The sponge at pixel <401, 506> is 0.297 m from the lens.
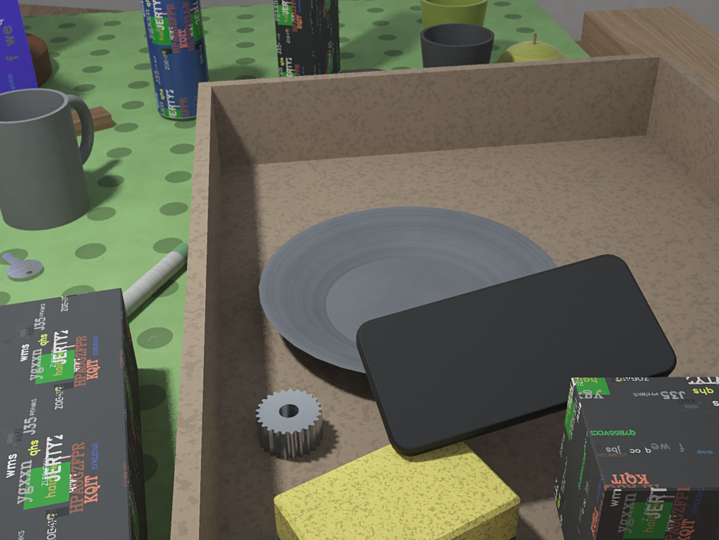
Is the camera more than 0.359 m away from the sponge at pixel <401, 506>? No.
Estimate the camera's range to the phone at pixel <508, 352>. 0.332 m.
